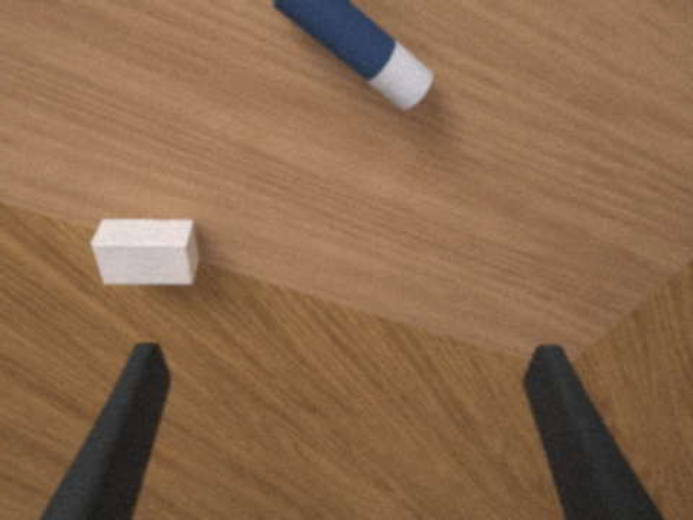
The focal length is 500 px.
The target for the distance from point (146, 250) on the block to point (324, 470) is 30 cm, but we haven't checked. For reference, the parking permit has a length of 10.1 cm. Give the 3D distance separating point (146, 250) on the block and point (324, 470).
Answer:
It comes to 26.9 cm.
